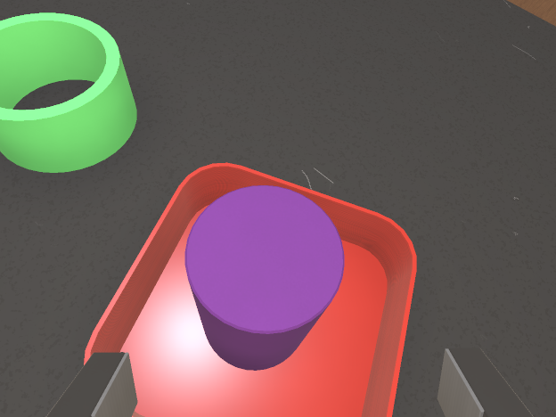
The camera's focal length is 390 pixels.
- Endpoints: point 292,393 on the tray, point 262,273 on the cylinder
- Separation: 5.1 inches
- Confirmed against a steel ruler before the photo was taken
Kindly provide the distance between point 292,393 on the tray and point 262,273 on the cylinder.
5.1 inches
